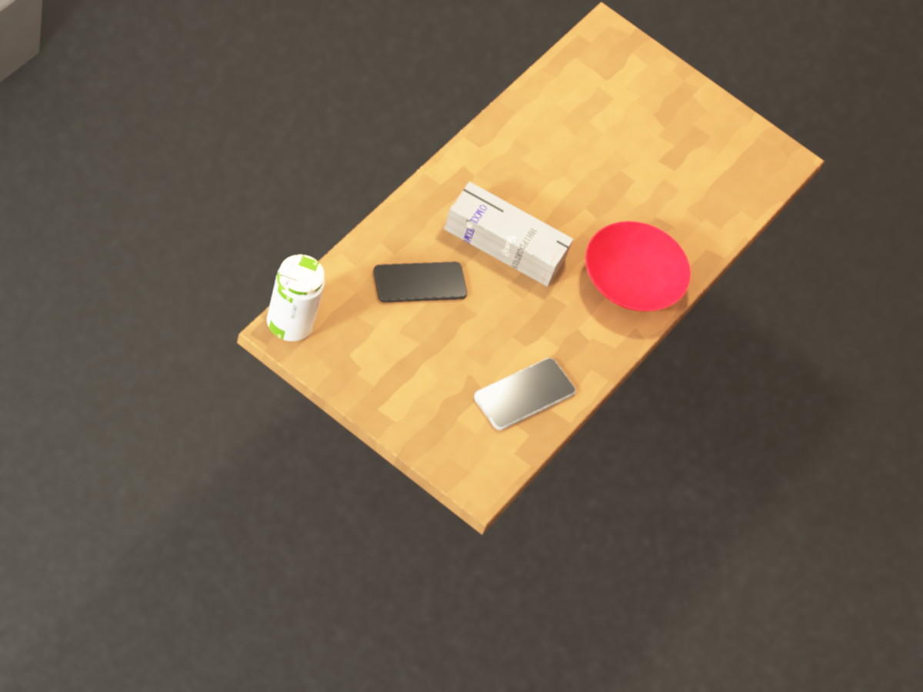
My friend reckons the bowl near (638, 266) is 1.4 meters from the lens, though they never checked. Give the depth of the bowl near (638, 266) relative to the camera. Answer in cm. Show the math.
True size ~ 17.9 cm
Edge pixels: (589, 242), (685, 290)
Size in pixels = sqrt((685 - 589)**2 + (290 - 242)**2) = 107 px
Focal length ~ 2310 px
Depth = focal length * true size / size in pixels = 2310 * 17.9 / 107 = 386.4 cm
